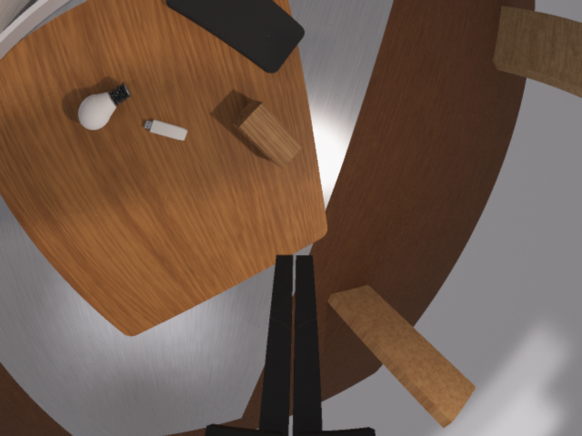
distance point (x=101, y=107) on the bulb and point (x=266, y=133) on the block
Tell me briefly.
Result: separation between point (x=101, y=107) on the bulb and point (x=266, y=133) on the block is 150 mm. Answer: 150 mm
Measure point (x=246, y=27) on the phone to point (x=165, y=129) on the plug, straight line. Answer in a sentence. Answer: I get 119 mm.
